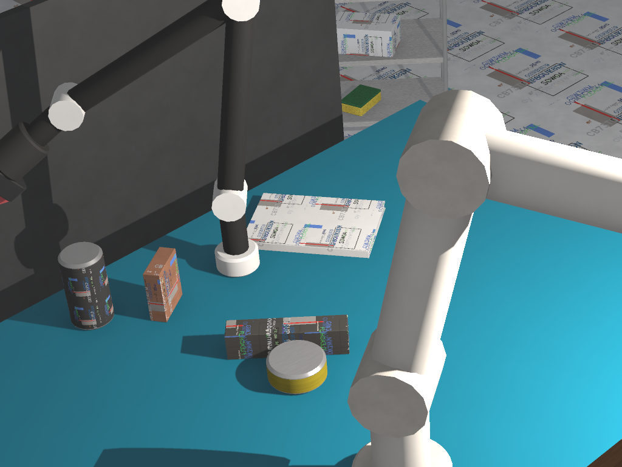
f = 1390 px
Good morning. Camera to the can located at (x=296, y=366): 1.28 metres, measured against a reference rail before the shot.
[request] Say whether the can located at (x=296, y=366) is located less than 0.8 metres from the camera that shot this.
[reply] No
